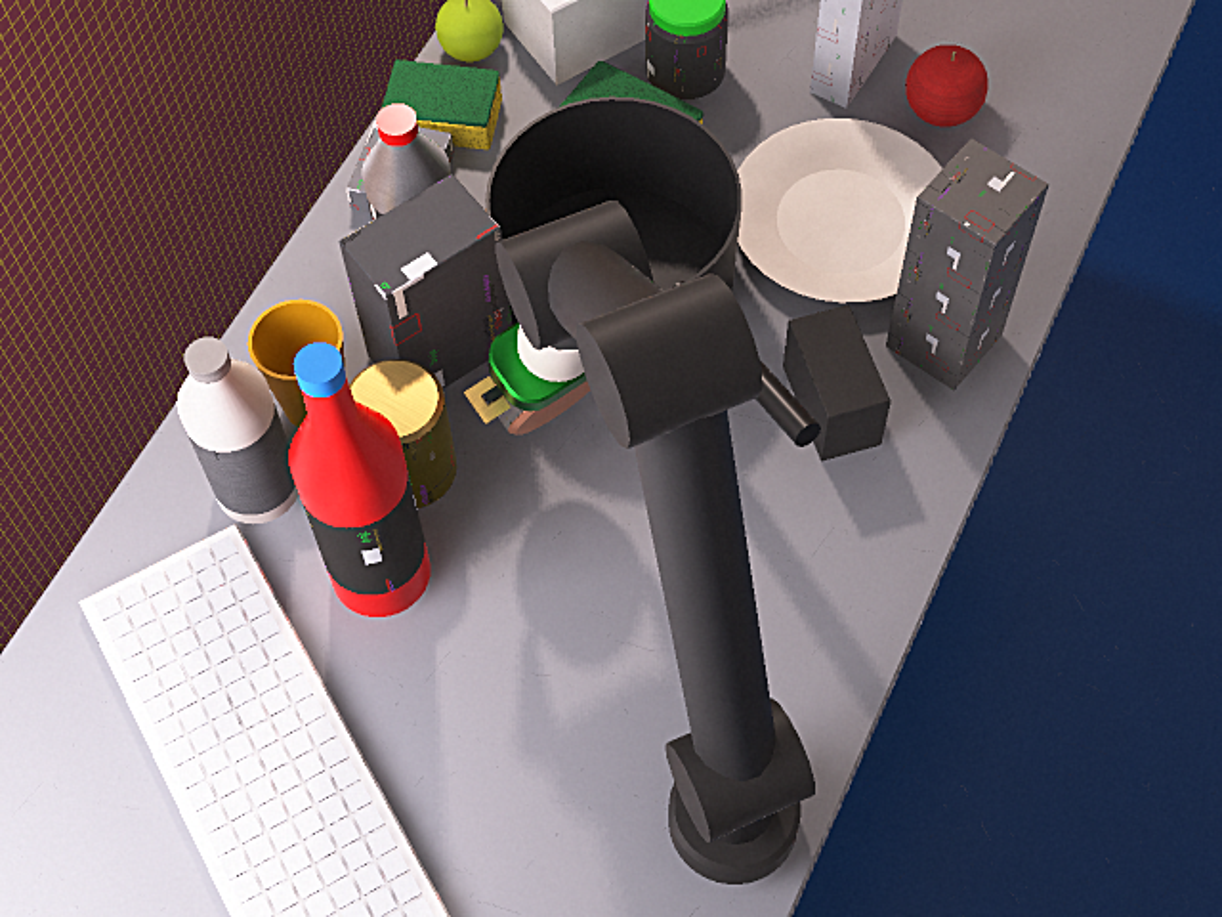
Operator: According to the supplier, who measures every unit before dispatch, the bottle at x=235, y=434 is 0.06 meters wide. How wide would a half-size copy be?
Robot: 0.03 meters.
